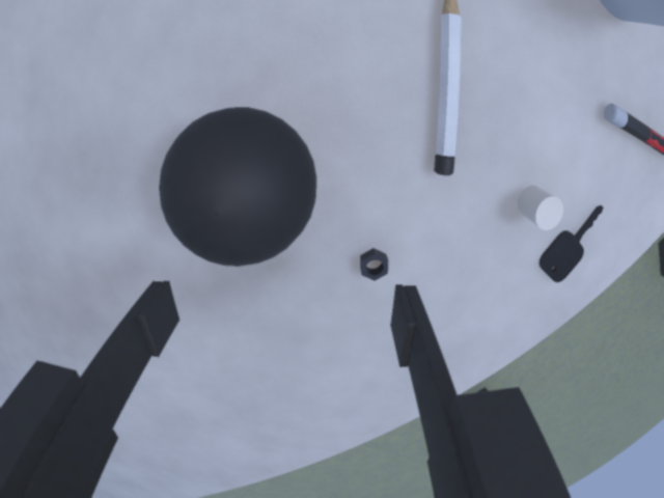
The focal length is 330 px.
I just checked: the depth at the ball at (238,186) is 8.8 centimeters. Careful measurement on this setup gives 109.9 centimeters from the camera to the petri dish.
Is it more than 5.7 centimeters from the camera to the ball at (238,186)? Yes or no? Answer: Yes.
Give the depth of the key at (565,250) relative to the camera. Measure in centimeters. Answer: 15.9
